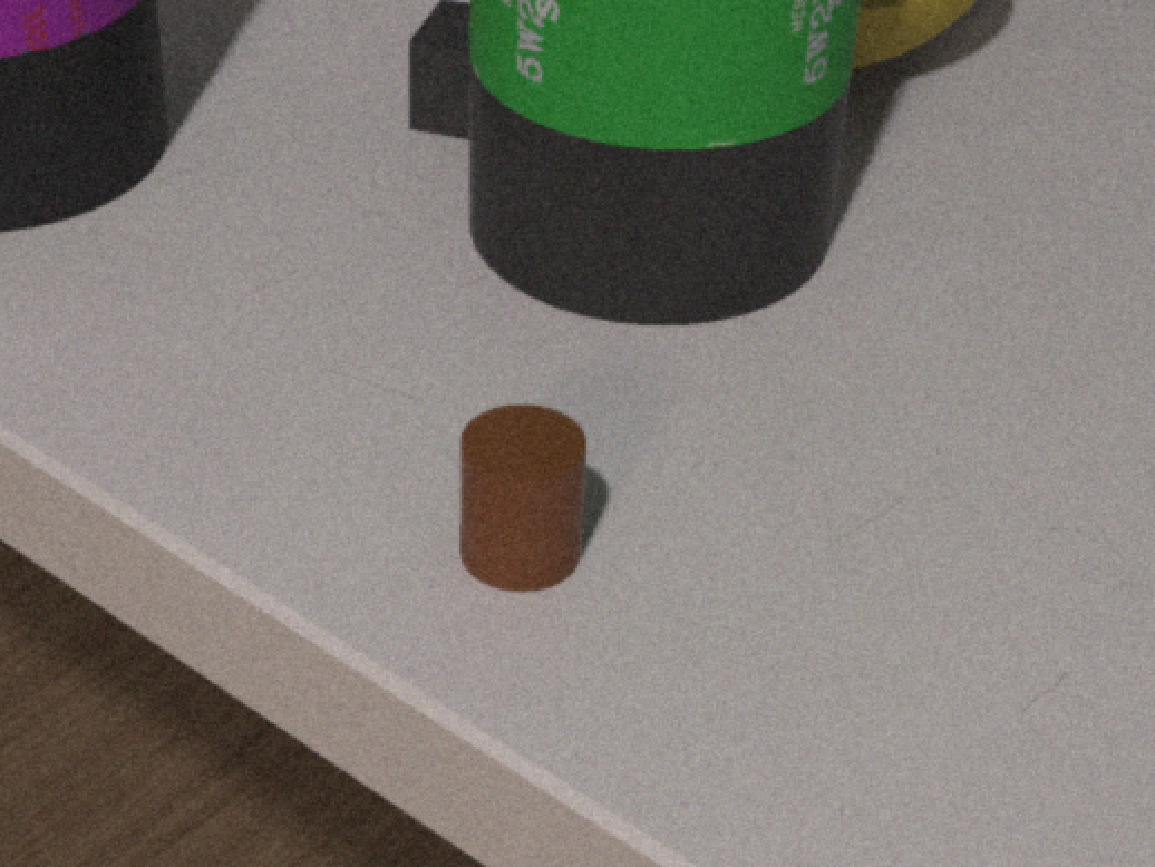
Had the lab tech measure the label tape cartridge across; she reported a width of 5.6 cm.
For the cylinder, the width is 2 cm.
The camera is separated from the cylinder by 36.7 cm.
